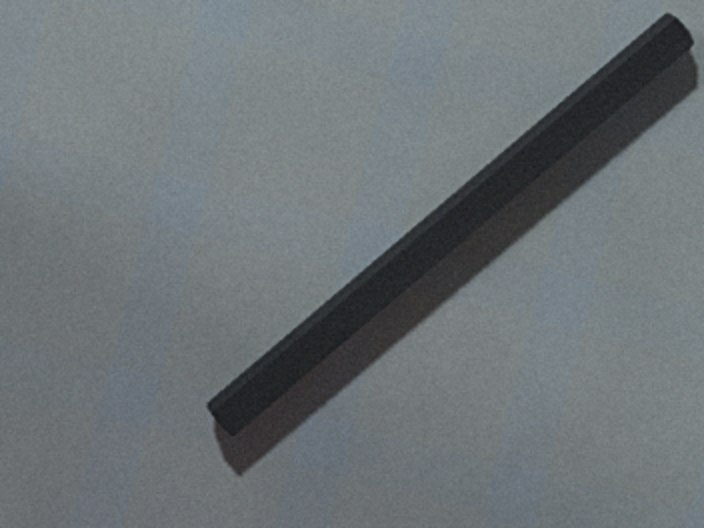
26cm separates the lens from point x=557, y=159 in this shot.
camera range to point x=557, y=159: 26cm
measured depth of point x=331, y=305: 26cm
